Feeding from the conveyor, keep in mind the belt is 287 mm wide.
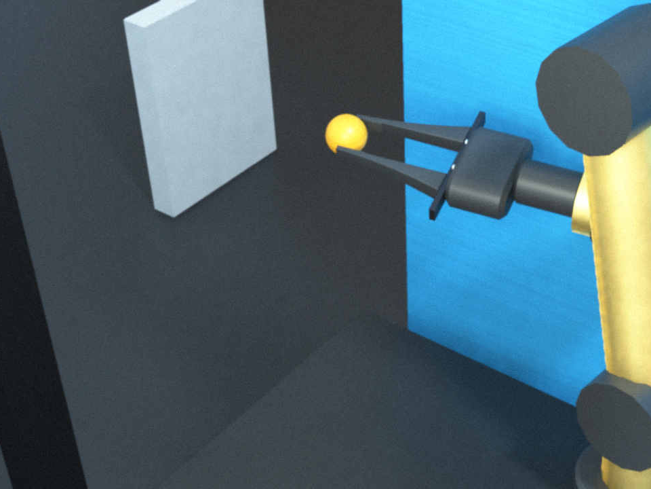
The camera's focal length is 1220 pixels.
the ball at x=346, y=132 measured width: 39 mm
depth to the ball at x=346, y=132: 1151 mm
